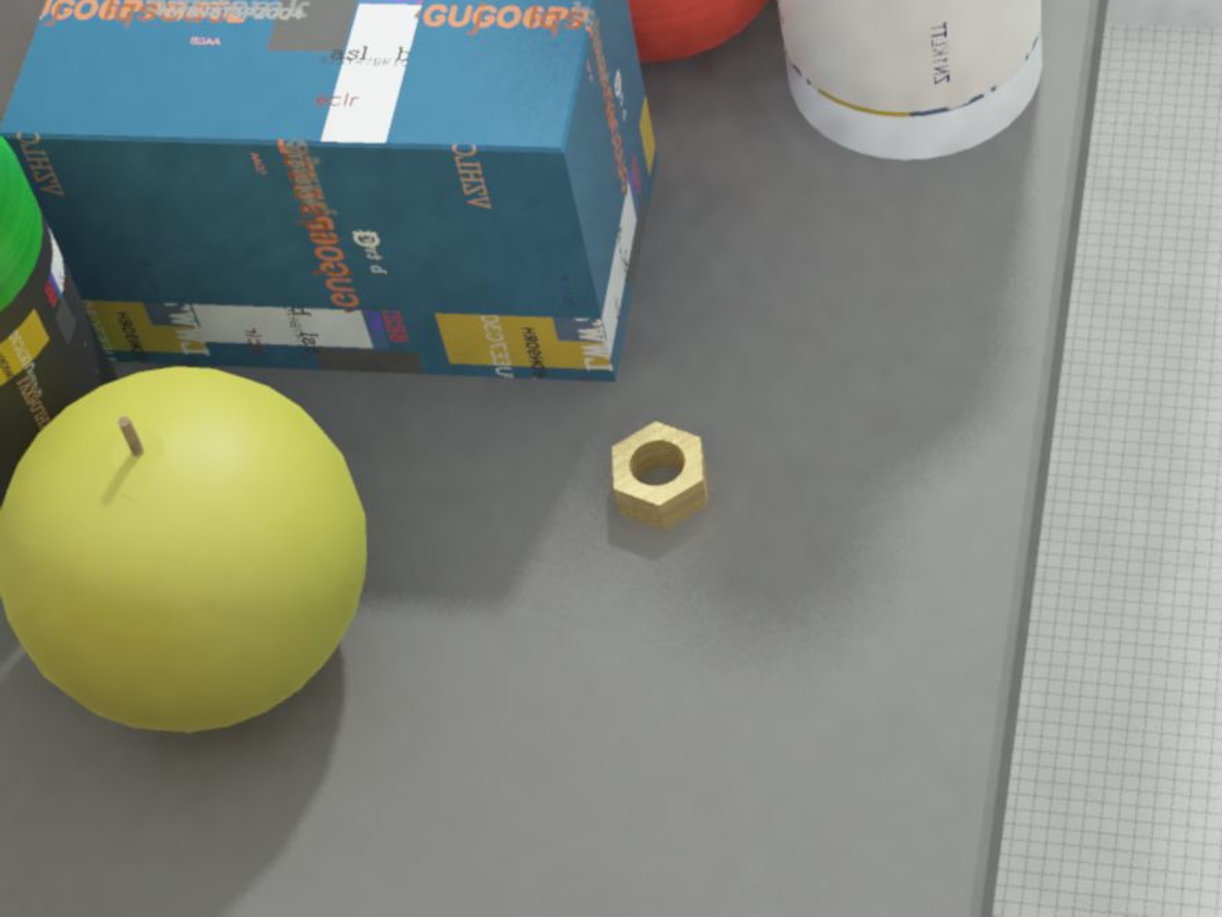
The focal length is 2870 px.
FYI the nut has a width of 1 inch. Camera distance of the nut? 31.4 inches
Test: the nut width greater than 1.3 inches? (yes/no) no
